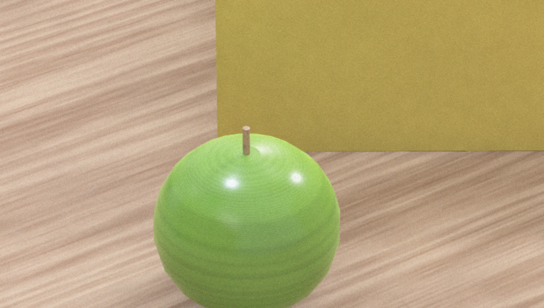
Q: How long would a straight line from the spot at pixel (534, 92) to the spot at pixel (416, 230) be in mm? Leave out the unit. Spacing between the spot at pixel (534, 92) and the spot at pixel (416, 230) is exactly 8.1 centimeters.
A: 81
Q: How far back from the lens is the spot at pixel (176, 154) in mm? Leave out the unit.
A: 907
